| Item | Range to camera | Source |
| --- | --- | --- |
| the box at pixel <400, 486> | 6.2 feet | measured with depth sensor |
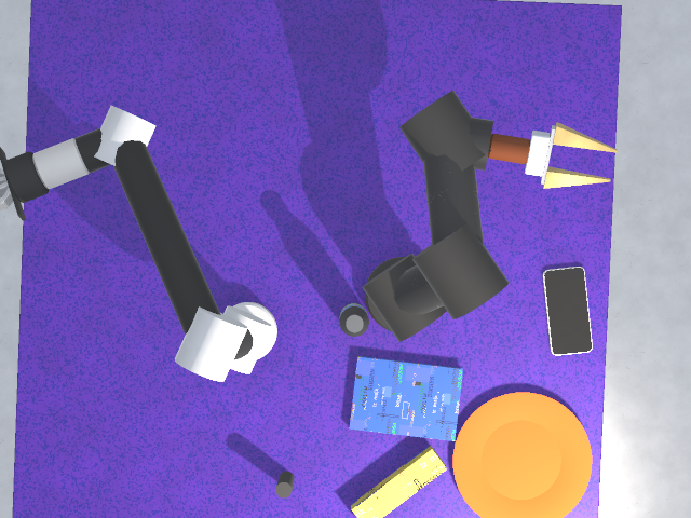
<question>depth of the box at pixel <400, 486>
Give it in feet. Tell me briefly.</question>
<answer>It's 6.2 feet away.</answer>
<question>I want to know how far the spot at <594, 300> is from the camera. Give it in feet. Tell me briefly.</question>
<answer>It's 6.3 feet away.</answer>
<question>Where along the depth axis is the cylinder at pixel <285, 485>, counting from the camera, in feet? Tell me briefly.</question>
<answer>It's 6 feet away.</answer>
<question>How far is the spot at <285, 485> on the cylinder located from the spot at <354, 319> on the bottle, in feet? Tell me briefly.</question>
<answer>1.1 feet</answer>
